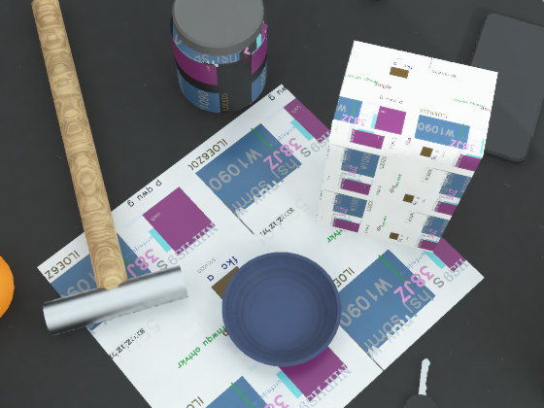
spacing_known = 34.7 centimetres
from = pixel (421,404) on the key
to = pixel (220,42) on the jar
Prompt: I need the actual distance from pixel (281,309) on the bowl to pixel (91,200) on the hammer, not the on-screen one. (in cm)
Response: 19.2

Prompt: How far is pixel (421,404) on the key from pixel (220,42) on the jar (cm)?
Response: 34.7

